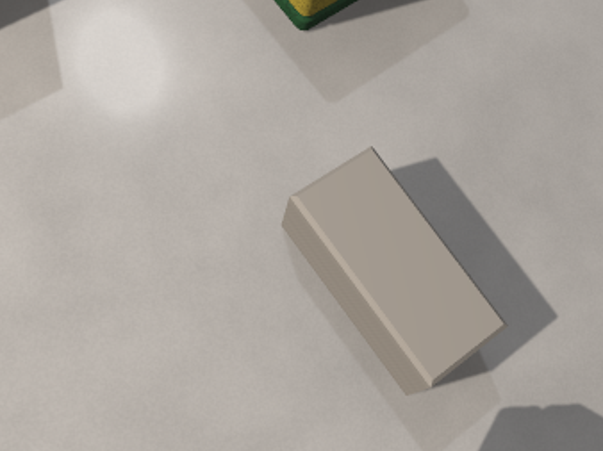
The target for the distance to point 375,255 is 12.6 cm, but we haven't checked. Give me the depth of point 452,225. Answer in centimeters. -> 19.6 cm
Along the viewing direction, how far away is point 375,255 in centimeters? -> 16.4 cm
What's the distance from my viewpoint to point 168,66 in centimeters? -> 20.1 cm
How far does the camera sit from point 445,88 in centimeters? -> 21.1 cm
